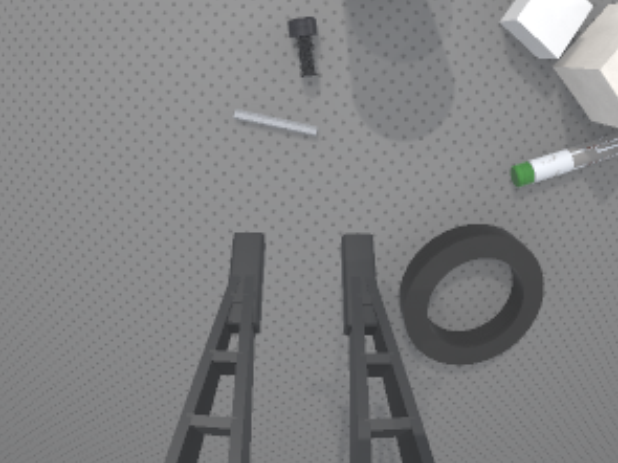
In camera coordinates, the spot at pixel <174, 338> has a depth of 0.368 m.
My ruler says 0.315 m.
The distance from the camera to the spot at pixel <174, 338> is 0.315 m.
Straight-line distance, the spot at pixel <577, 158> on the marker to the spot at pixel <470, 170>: 0.07 m.
